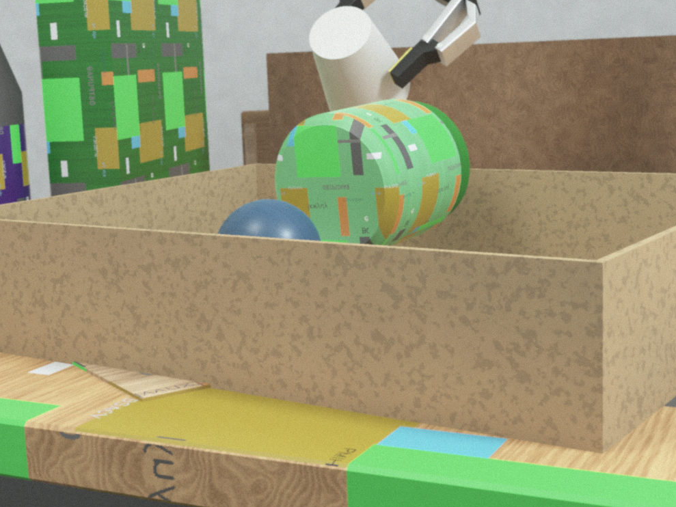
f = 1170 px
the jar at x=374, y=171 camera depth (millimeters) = 659
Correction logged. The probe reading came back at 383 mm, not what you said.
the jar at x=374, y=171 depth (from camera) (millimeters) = 383
